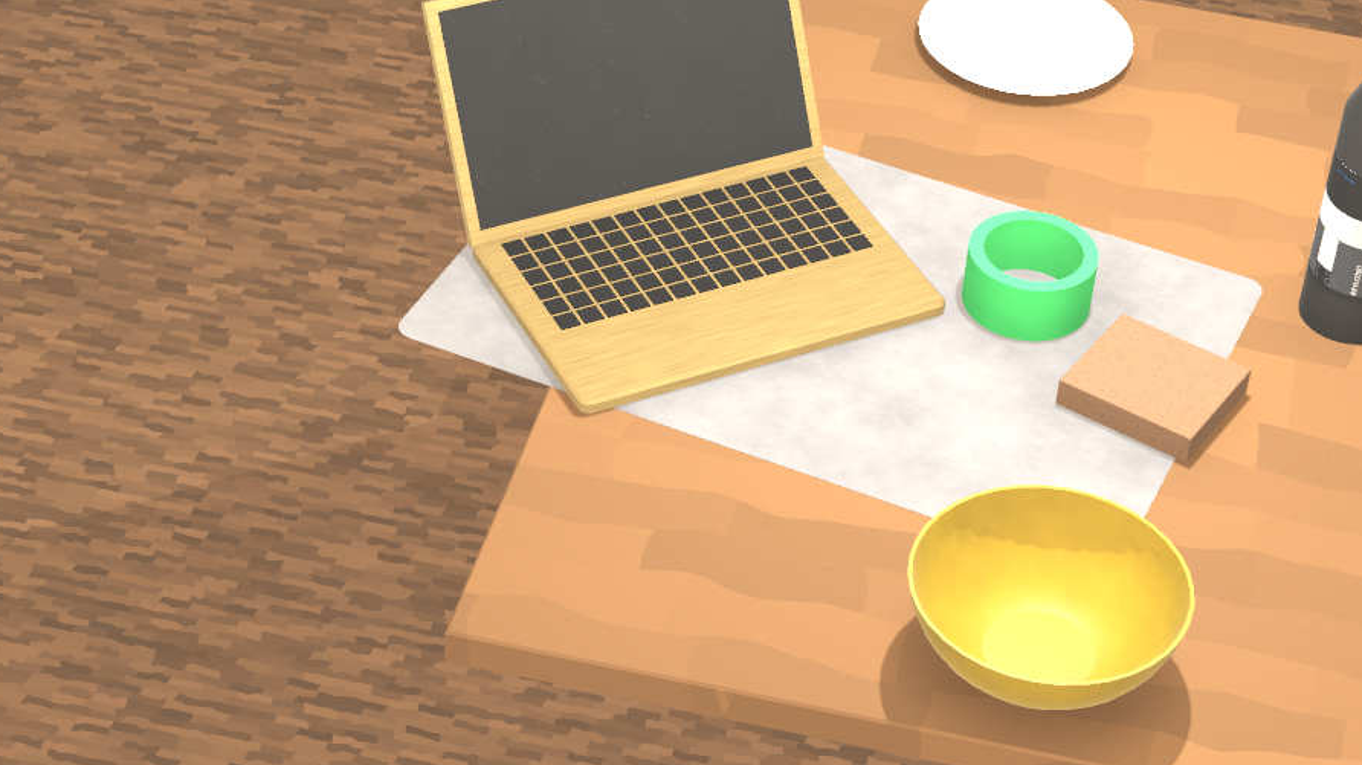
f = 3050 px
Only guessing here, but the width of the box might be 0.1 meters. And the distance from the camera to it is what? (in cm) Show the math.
Physical span ≈ 11.4 cm
Edge pixels: (1083, 354), (1222, 418)
Span in the image = √((1222 - 1083)² + (418 - 354)²) = 153 px
Distance from the camera = focal length × physical span / span in the image = 3050 × 11.4 / 153 = 227.3 cm
